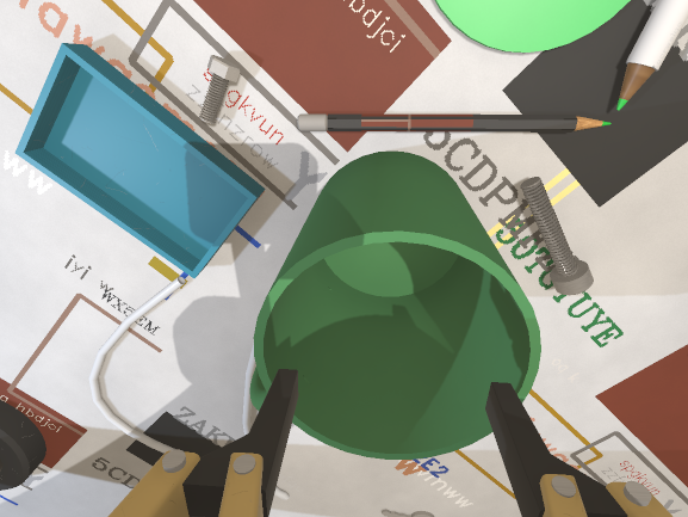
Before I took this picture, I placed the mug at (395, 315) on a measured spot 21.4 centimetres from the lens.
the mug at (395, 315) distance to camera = 21.4 centimetres
